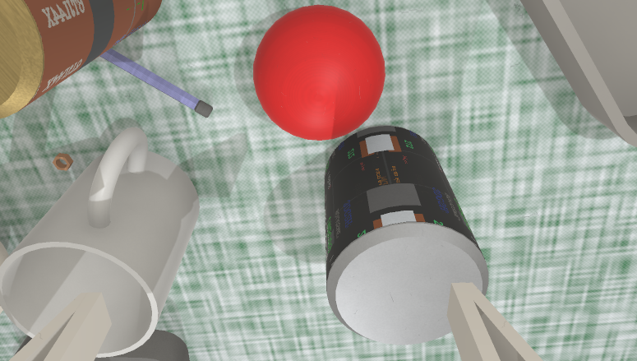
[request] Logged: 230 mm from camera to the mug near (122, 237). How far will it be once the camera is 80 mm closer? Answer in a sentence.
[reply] It works out to 150 mm.
